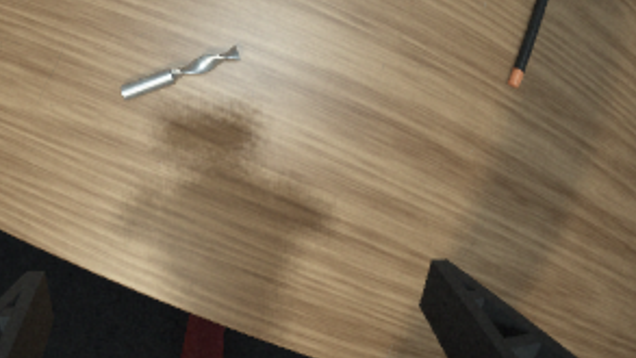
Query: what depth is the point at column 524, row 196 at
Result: approx. 0.421 m
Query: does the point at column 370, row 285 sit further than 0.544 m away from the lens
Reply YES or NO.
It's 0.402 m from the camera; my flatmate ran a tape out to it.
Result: NO
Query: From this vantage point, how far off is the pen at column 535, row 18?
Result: approx. 0.375 m
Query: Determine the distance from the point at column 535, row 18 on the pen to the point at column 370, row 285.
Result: approx. 0.255 m
